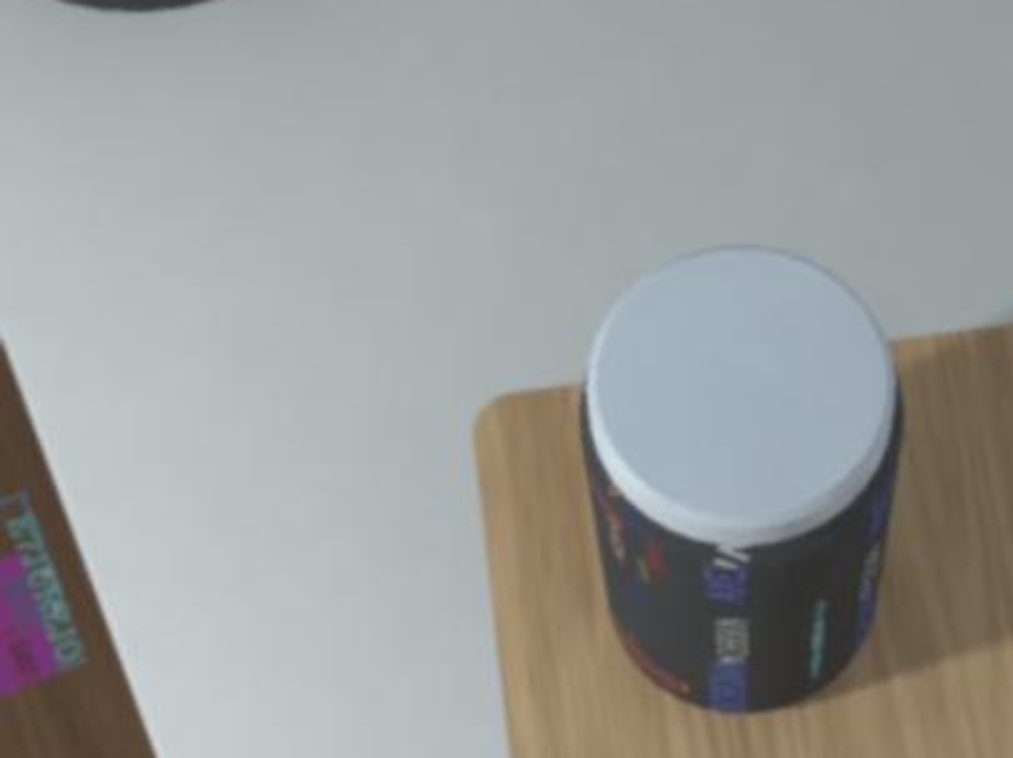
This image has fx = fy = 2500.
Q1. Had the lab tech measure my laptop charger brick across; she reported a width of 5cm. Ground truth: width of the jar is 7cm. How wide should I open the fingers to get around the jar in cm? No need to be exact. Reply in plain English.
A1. You said it's 7cm.

